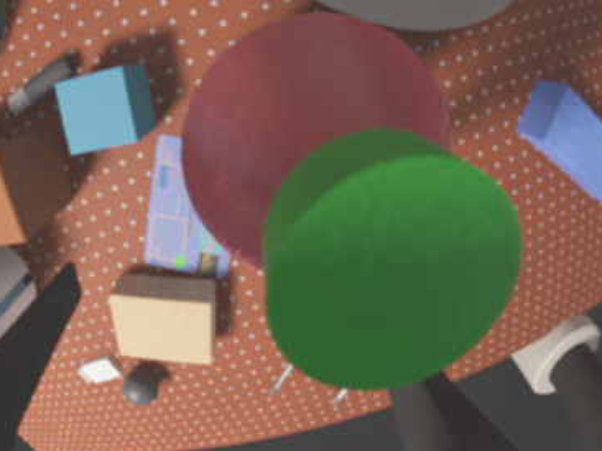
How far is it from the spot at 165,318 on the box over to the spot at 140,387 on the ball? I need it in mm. 79mm
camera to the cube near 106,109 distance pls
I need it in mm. 153mm
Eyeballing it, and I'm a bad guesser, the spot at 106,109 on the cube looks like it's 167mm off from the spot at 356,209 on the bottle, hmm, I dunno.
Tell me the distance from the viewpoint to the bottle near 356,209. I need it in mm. 34mm
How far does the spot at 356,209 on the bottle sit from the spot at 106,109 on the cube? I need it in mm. 160mm
